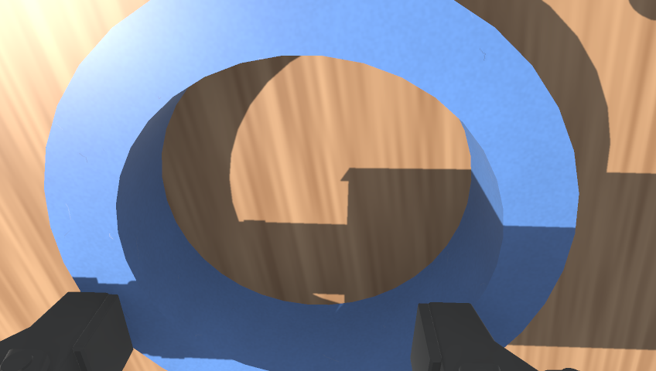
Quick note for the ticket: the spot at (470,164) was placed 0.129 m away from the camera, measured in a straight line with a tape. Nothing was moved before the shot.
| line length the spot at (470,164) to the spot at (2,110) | 0.137 m. |
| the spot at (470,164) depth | 0.129 m. |
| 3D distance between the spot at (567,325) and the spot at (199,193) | 0.137 m. |
